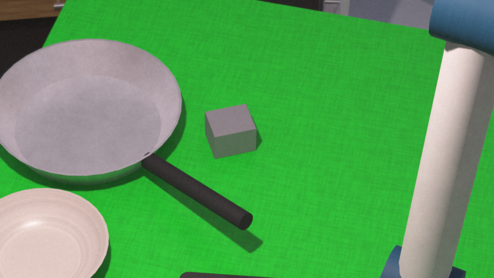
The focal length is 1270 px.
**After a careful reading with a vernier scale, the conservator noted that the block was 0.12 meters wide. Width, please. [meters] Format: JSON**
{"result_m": 0.12}

